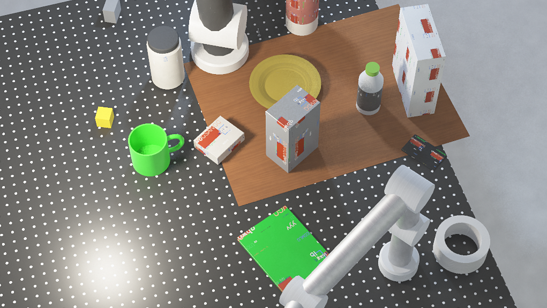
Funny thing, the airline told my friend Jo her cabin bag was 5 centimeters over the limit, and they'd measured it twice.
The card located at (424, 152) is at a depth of 240 centimeters.
